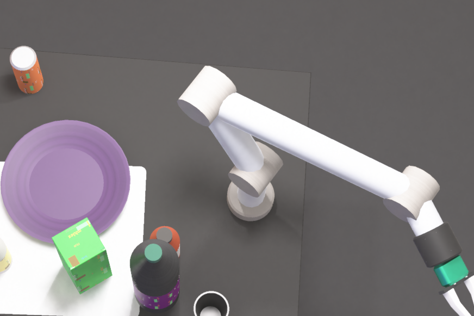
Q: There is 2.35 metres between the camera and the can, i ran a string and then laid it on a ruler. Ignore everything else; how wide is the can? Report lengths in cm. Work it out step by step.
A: Depth ≈ 235.0 cm (from the question)
Edge pixels: (14, 74), (38, 65)
Span in pixels = √((38 - 14)² + (74 - 65)²) = 26 px
Focal length ≈ 1180 px
Real span = depth · span in pixels / focal length = 235.0 · 26 / 1180 = 5.2 cm
